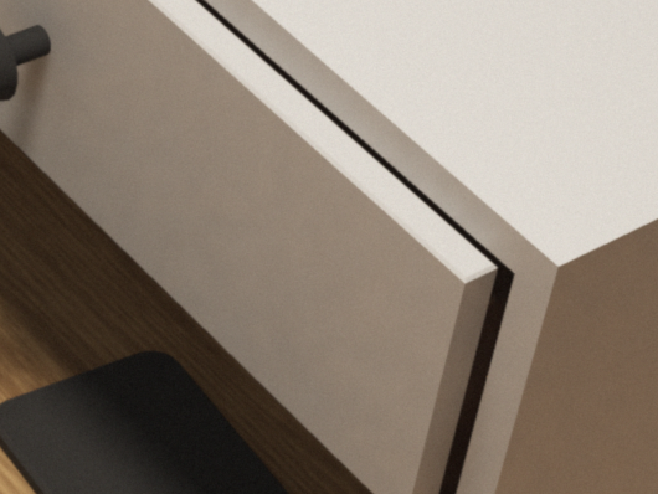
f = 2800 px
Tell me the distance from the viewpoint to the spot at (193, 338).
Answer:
102.6 cm or so.
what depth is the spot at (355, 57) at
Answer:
79.3 cm.
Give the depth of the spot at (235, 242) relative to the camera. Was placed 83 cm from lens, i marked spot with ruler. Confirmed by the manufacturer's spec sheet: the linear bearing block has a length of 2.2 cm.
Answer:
83 cm from the camera.
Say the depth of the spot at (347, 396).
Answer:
81.2 cm from the camera.
